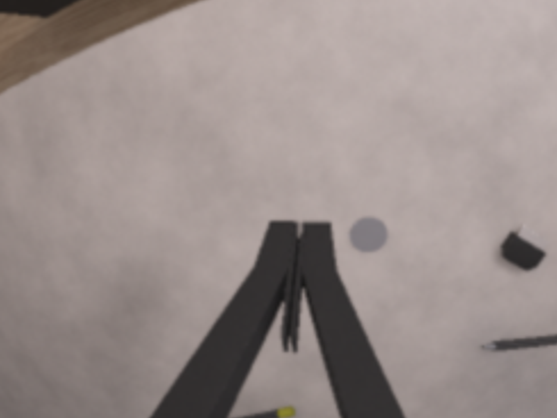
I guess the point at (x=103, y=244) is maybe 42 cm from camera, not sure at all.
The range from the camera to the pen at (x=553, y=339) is 27.4 cm.
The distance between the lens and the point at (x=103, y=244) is 30 cm.
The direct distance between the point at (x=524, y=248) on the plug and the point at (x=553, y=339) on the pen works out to 10 cm.
